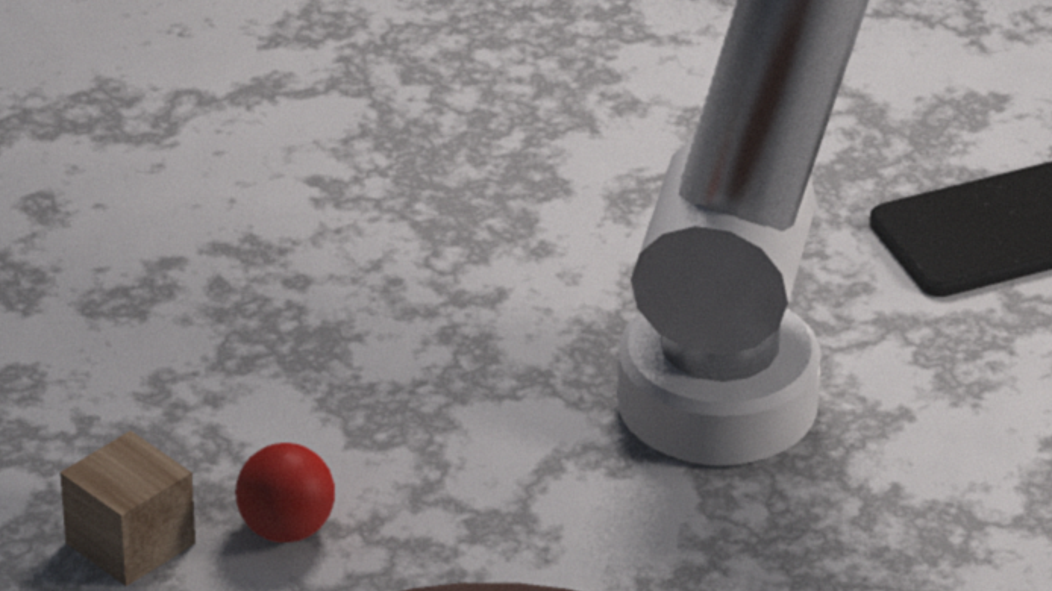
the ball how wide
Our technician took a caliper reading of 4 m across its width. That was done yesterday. I think there's been a mix-up: it looks like 4cm, not 4 m.
